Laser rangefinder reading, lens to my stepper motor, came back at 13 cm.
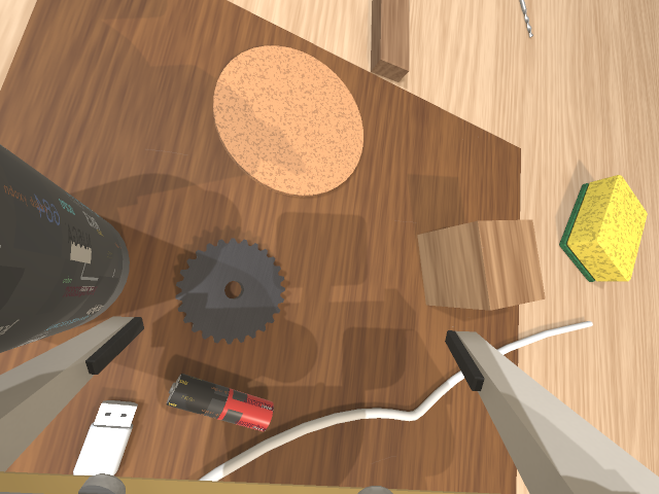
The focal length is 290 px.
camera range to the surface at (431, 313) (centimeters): 22
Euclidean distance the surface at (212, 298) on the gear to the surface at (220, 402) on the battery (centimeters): 5
